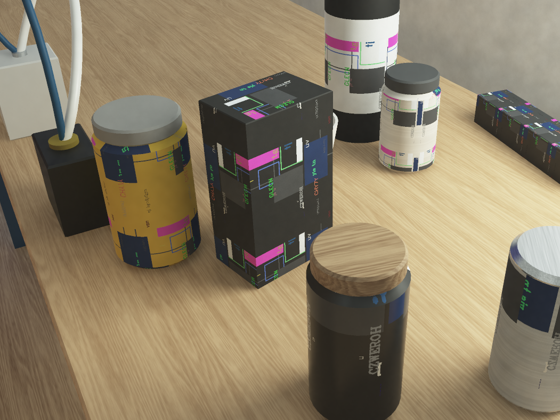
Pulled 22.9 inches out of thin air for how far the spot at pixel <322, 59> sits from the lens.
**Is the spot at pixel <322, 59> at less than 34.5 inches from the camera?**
Nope

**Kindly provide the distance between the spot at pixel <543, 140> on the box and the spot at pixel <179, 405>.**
19.6 inches

